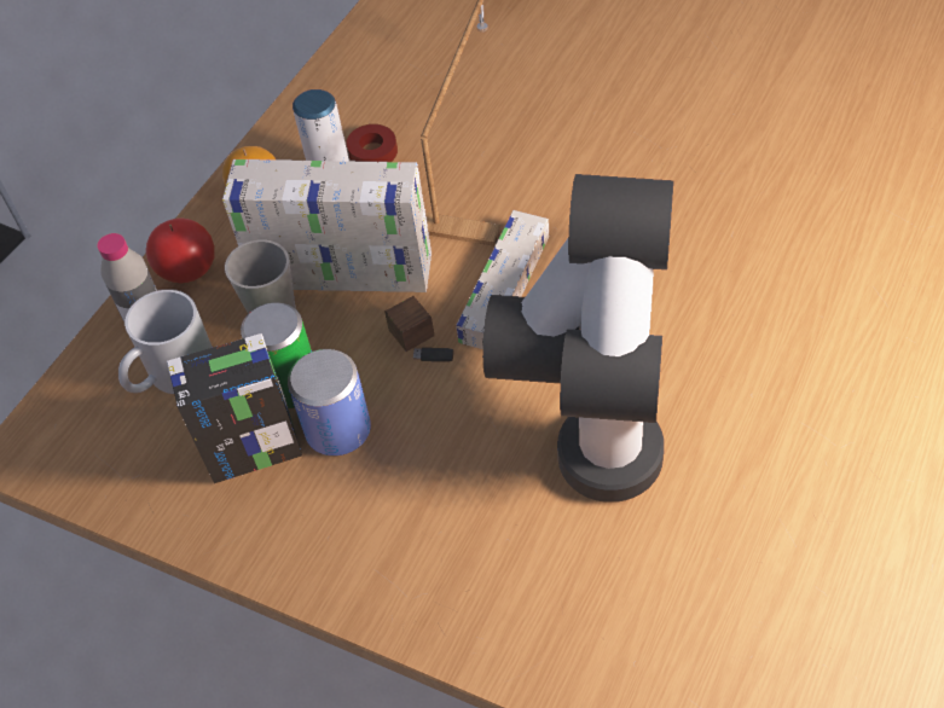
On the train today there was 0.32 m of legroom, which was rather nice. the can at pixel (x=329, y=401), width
0.07 m
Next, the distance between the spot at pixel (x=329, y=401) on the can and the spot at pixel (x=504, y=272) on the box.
0.3 m
